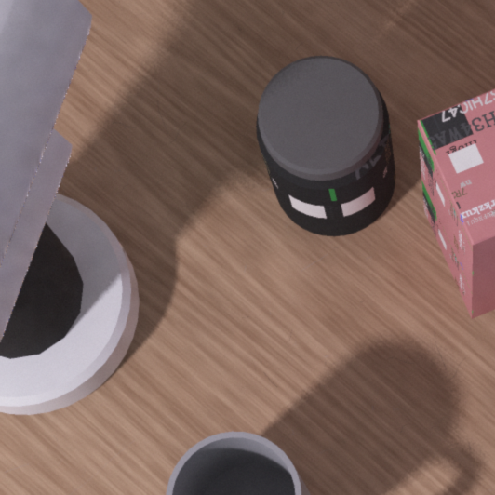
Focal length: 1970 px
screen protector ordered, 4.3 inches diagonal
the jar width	2.6 inches.
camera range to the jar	38.5 inches.
